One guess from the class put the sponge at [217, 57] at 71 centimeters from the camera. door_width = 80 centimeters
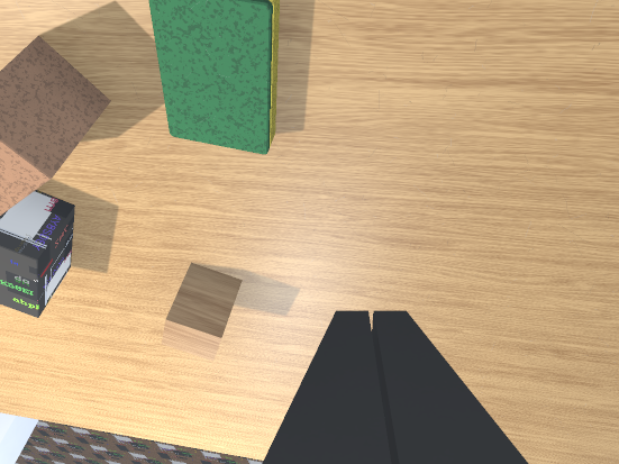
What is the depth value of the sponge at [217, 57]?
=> ~32.3 centimeters.
